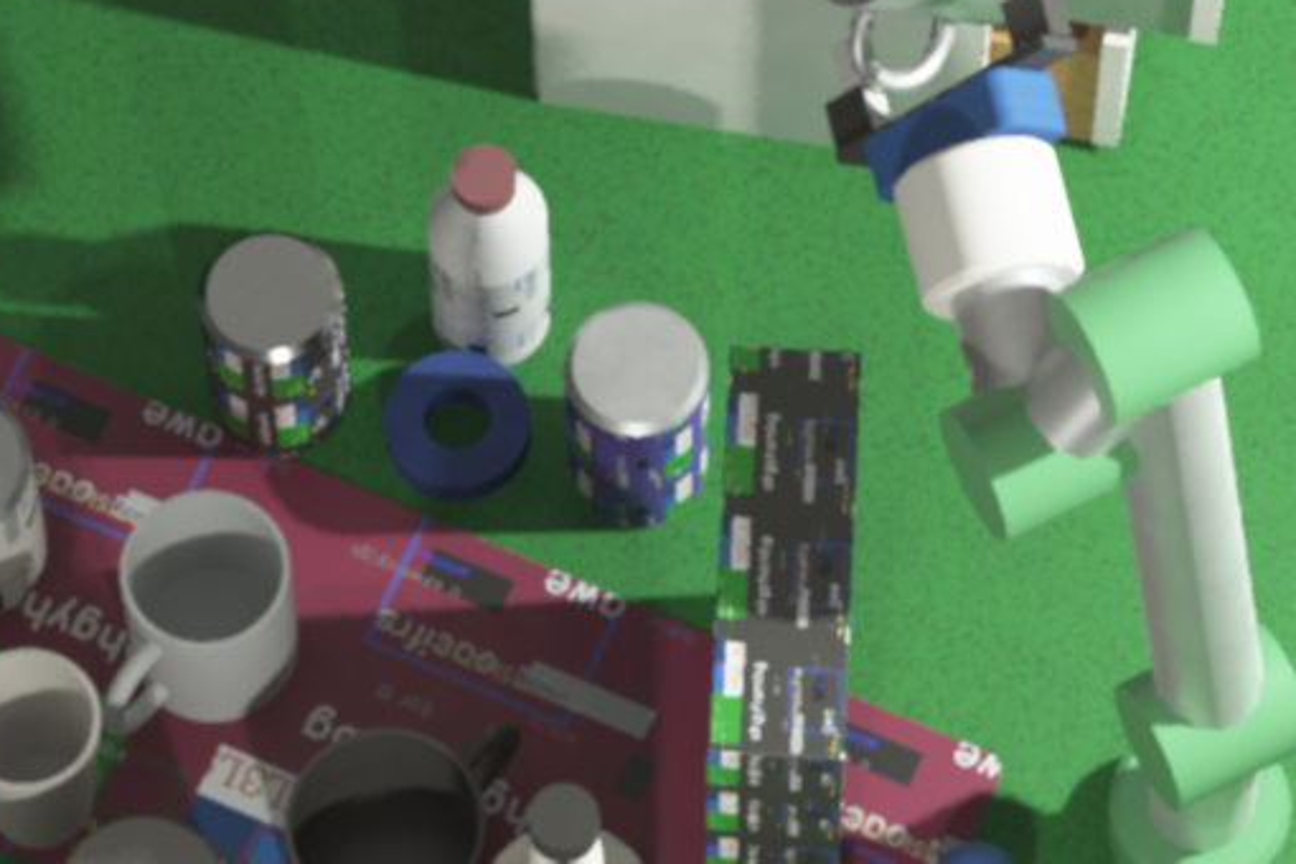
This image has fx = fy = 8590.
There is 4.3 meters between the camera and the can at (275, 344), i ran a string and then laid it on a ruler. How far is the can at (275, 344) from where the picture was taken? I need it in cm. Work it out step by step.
Distance from the camera = 430.0 cm (given)
There's nothing to calculate: the depth is 430.0 cm.
